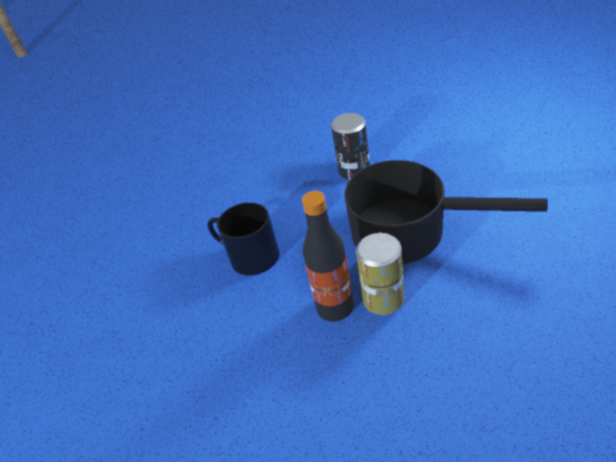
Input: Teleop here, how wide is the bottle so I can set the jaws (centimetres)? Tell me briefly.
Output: About 5.7 cm across.
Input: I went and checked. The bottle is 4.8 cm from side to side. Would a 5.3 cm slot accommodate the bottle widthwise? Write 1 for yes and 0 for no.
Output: 1
